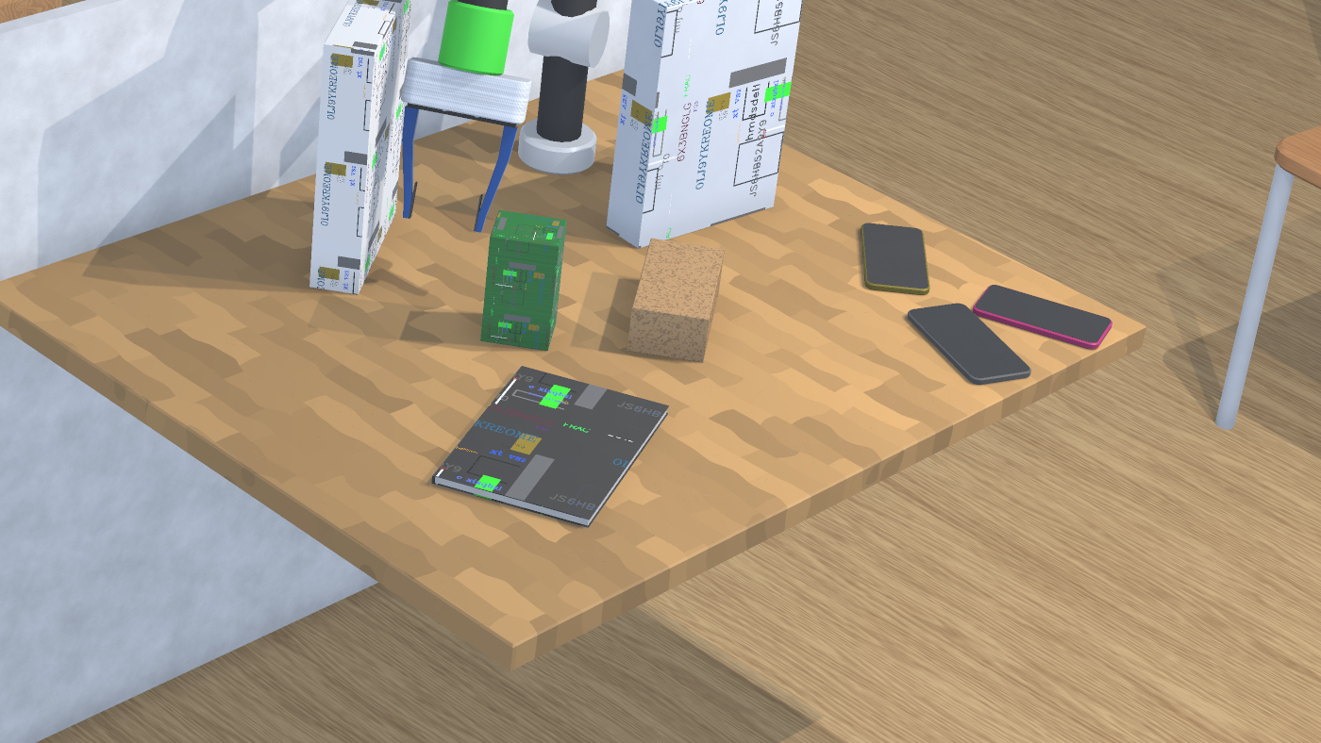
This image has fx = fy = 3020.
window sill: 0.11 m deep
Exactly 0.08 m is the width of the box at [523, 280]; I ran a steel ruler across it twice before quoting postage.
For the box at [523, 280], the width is 0.08 m.
